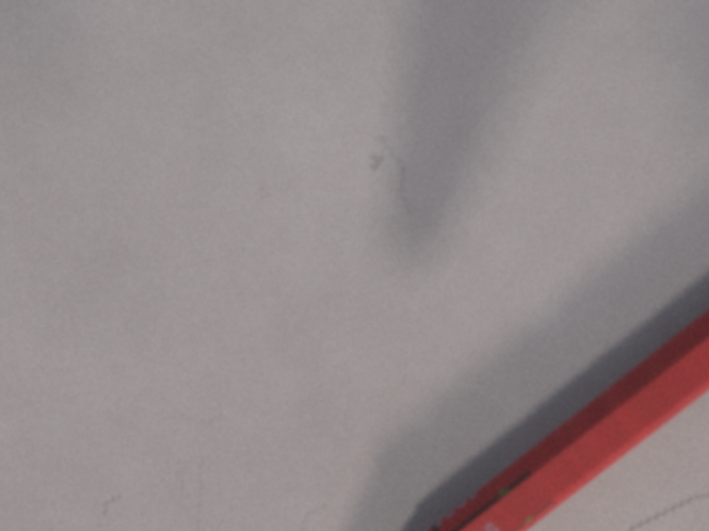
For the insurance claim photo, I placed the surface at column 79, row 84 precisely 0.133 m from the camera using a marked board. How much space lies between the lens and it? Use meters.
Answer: 0.133 m
